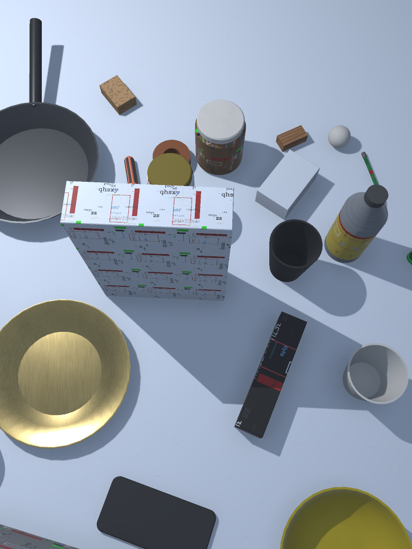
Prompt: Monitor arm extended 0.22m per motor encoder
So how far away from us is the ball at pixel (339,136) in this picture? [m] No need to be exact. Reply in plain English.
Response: The z-distance from the camera to the ball at pixel (339,136) is 0.91m.

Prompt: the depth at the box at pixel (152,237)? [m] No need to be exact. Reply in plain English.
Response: The z-distance from the camera to the box at pixel (152,237) is 0.61m.

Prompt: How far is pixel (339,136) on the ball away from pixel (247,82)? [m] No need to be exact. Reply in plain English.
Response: Measured point to point, pixel (339,136) on the ball and pixel (247,82) are 0.22m apart.

